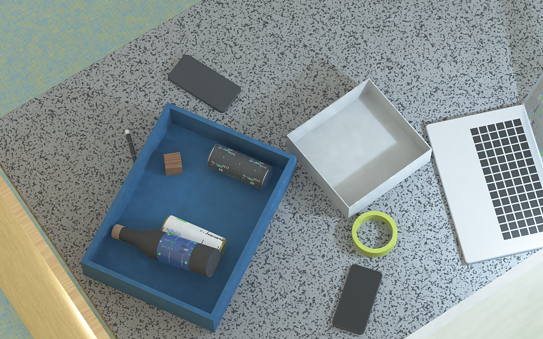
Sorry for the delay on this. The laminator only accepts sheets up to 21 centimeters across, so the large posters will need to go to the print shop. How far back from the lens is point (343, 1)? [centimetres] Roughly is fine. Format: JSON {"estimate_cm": 400}
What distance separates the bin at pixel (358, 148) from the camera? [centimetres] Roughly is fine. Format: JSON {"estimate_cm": 385}
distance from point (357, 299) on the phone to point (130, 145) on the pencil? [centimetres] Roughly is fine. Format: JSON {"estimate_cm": 59}
